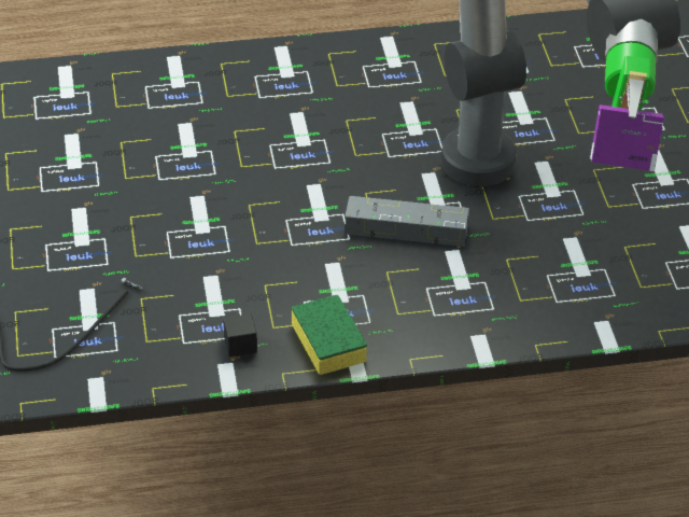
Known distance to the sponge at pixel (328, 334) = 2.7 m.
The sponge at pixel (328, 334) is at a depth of 2.7 m.
